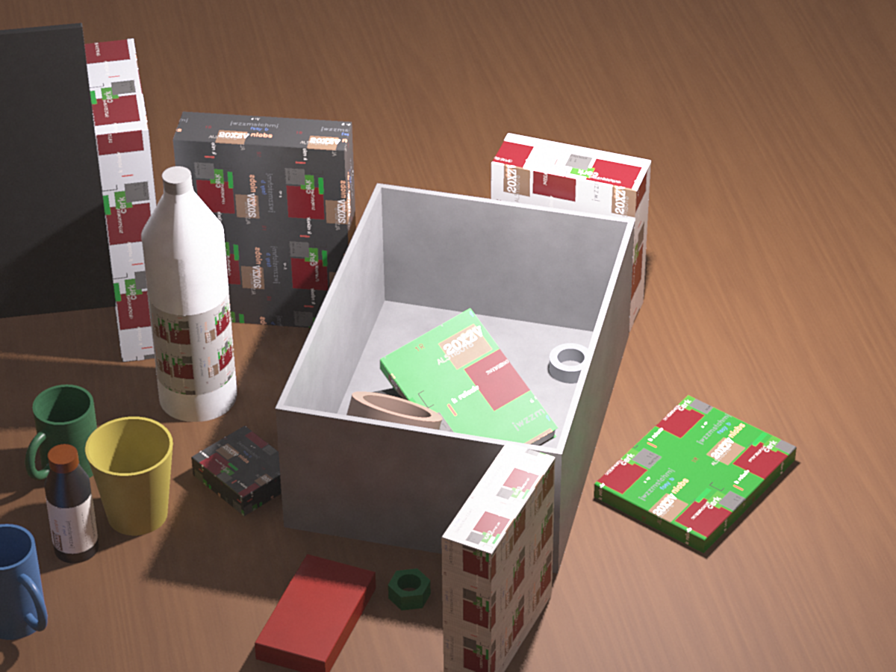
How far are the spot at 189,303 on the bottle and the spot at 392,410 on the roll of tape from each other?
I get 0.25 metres.
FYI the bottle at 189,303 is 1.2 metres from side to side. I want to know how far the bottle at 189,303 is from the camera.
Approximately 2.67 metres.
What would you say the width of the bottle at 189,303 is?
I think there's been a mix-up: it looks like 0.09 metres, not 1.2 metres.
